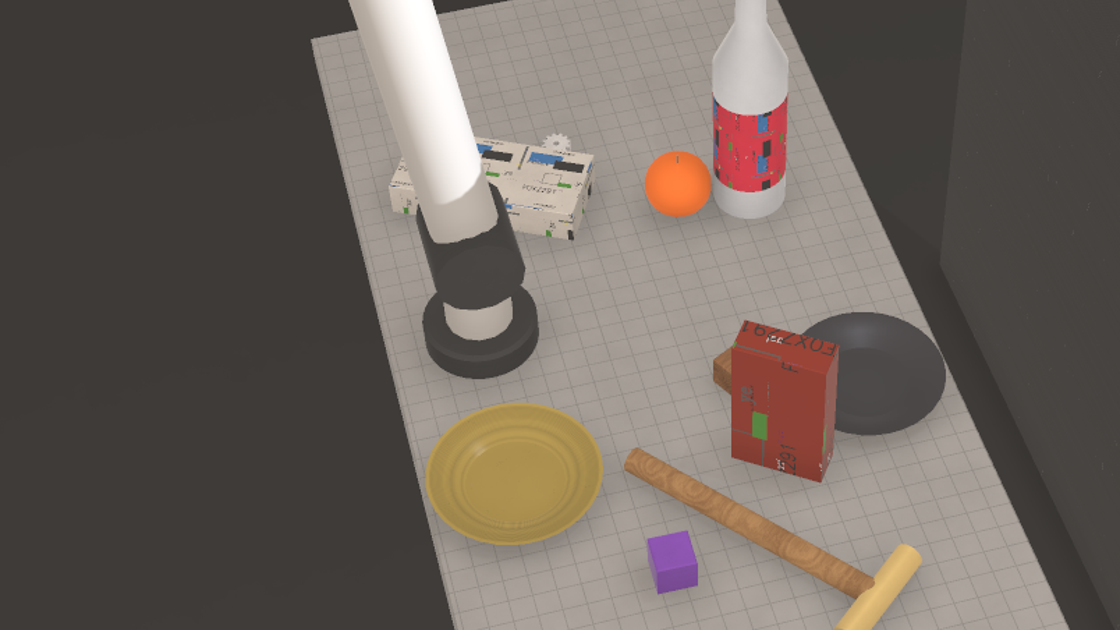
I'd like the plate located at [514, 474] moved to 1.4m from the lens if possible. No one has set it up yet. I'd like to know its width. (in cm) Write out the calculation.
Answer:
Depth: about 208.7 cm
Edge pixels: (425, 473), (602, 473)
Size in the image = 602 - 425 = 177 px
Focal length: about 2210 px
Actual size = depth * size in the image / focal length = 208.7 * 177 / 2210 = 16.7 cm
